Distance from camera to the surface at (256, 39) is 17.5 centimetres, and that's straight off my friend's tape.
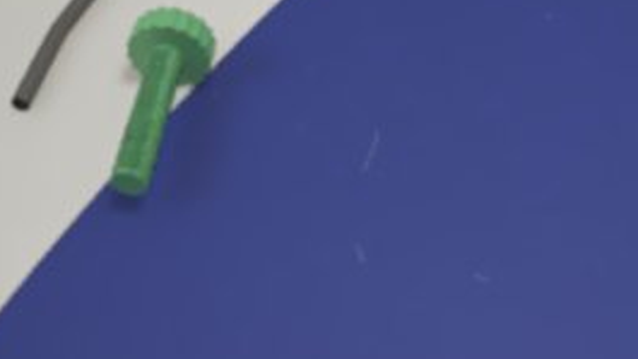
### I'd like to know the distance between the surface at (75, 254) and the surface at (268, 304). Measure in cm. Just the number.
3.9

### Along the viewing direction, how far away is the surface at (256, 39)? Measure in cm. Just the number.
17.5

